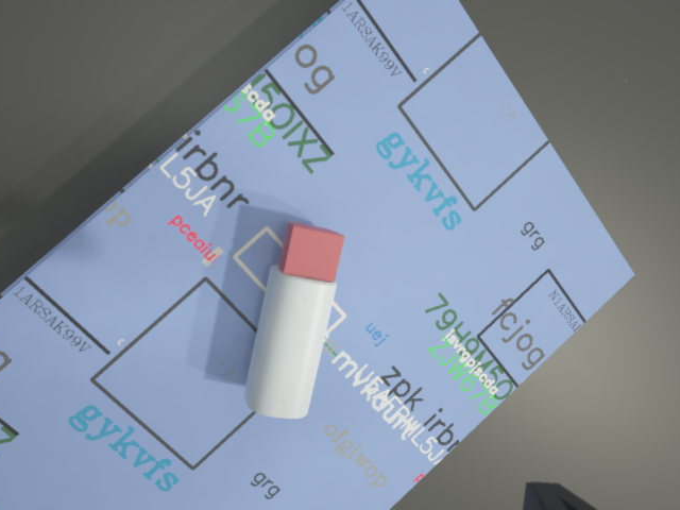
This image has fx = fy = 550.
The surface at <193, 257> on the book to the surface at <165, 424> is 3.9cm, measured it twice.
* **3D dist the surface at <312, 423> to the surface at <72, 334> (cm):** 5.9
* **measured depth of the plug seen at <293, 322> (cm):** 11.3
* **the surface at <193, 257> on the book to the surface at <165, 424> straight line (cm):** 3.9
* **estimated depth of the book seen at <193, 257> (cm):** 12
